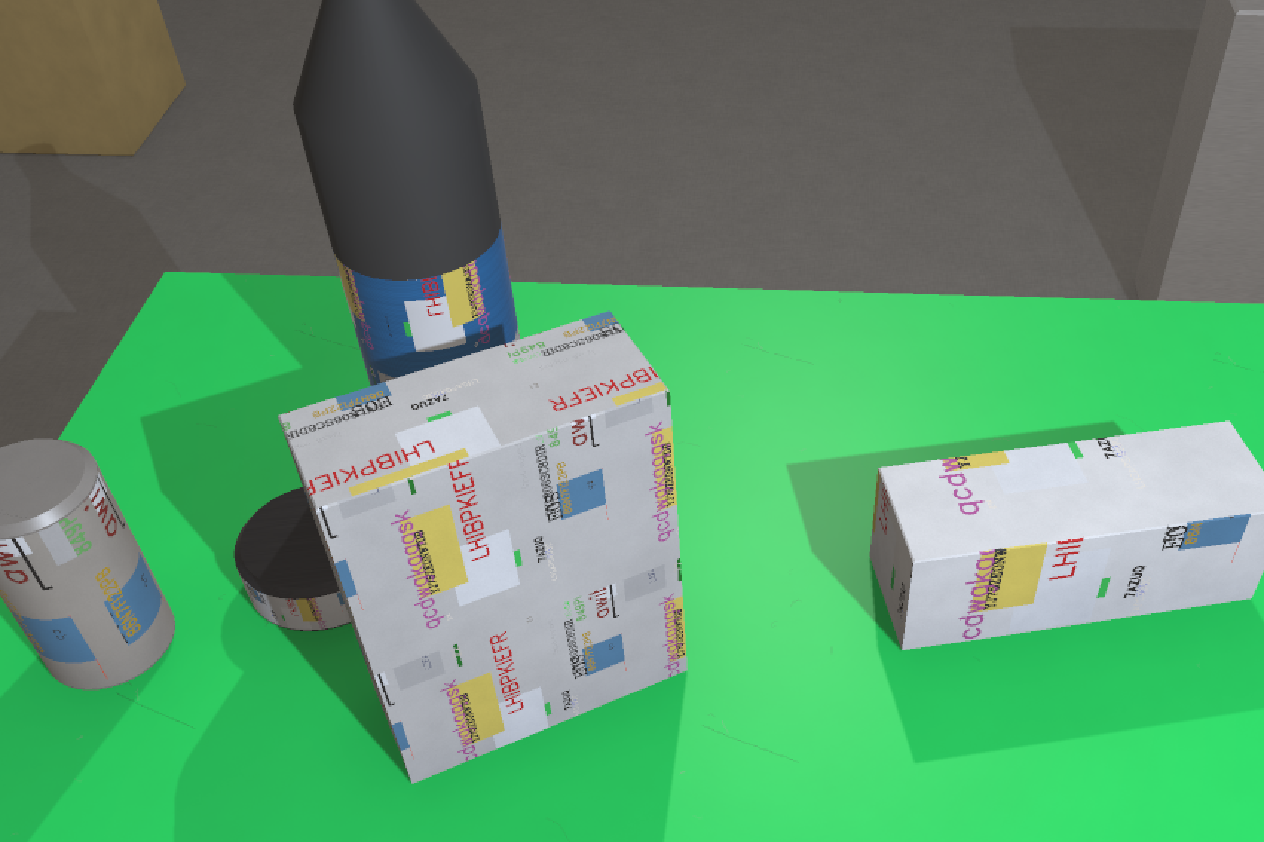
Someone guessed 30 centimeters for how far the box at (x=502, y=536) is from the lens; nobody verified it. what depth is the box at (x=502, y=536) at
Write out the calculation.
Actual size: about 14.8 cm
Opposite edges: (343, 600), (674, 482)
Apparent size = sqrt((674 - 343)^2 + (600 - 482)^2) = 351 px
Focal length: about 1290 px
Distance from the camera = focal length * actual size / apparent size = 1290 * 14.8 / 351 = 54.4 cm
